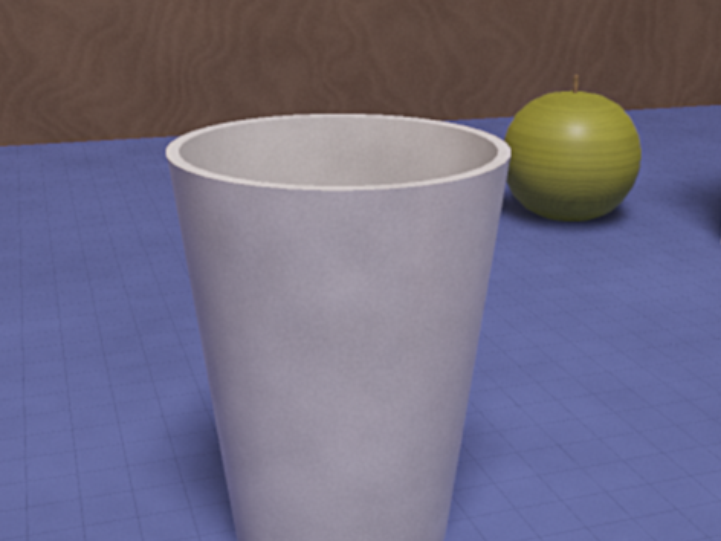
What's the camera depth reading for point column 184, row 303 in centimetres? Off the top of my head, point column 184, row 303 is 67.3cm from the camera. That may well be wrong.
47.4cm

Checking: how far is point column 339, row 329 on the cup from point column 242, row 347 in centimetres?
2.7cm

